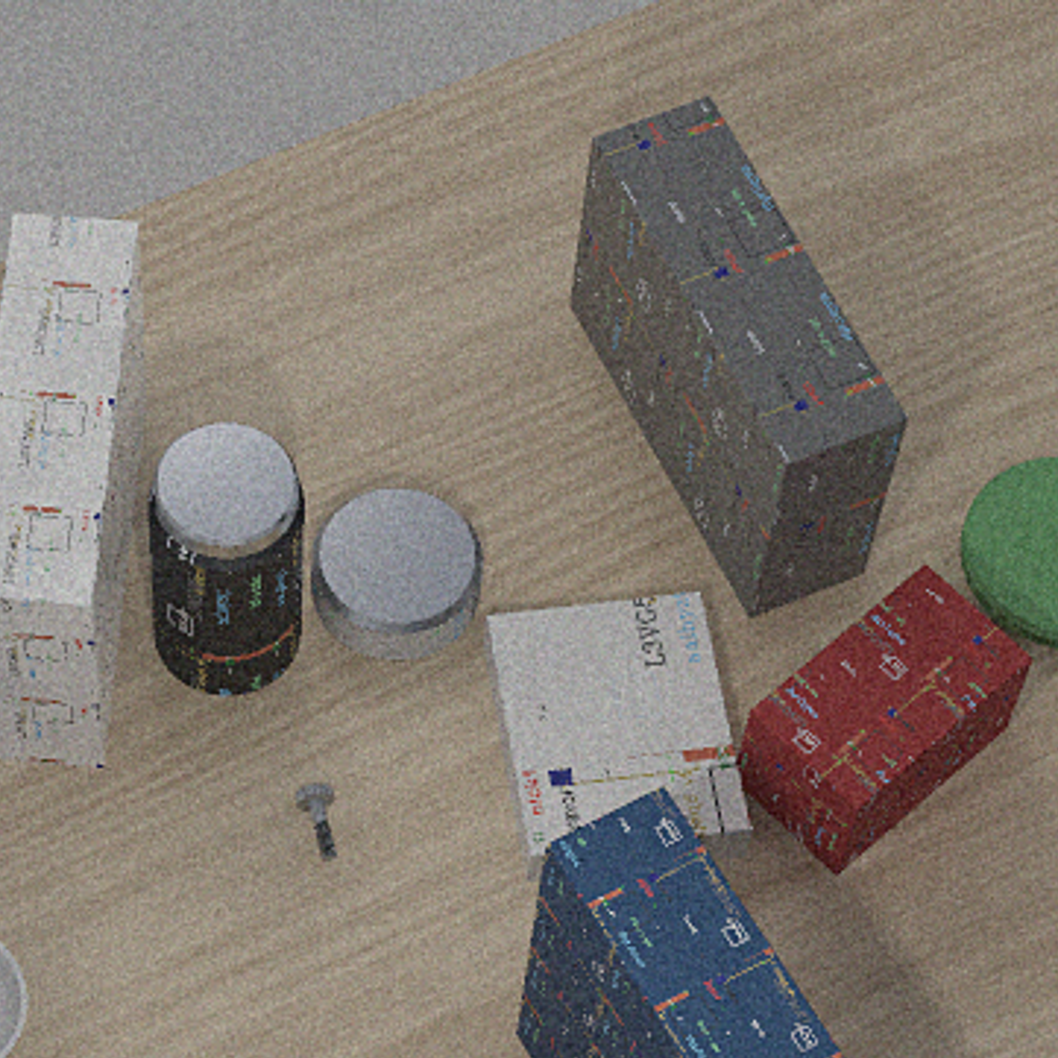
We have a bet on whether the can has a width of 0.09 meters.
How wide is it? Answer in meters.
Roughly 0.08 meters.
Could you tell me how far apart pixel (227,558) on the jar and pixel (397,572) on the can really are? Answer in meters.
approx 0.14 meters
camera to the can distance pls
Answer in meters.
Looks like 1.84 meters.
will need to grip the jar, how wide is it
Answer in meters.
I'd estimate 0.07 meters.
